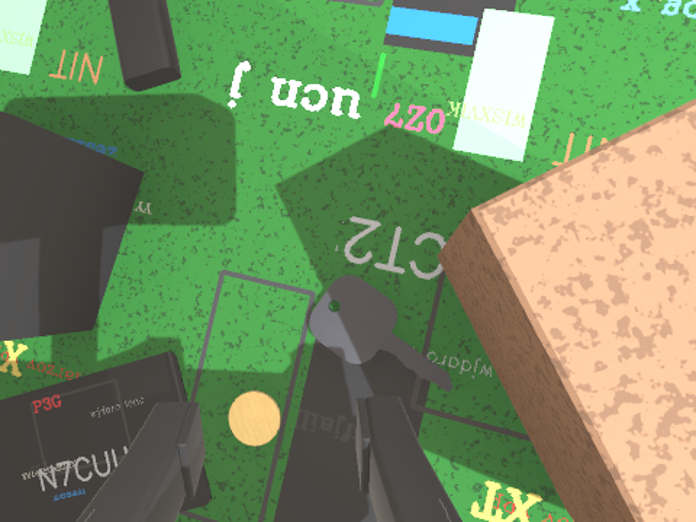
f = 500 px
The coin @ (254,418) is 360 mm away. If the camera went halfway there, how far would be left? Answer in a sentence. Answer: Going by the figure you gave, it's 180 mm.
